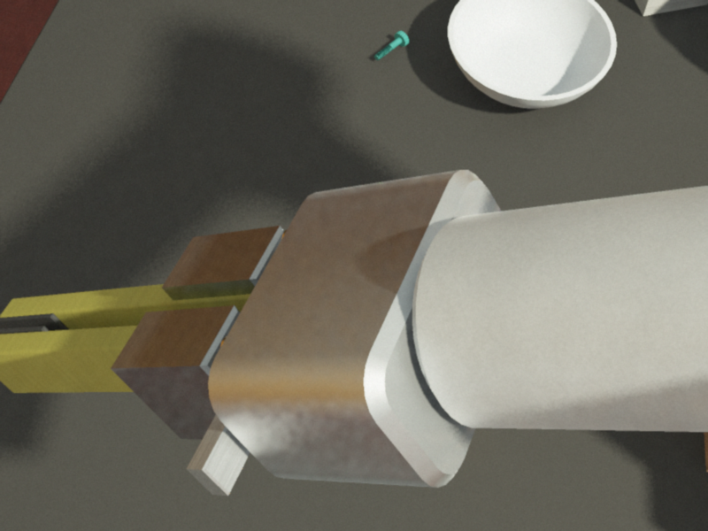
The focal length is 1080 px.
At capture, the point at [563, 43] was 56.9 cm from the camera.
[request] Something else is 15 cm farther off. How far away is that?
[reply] It works out to 71.9 cm.
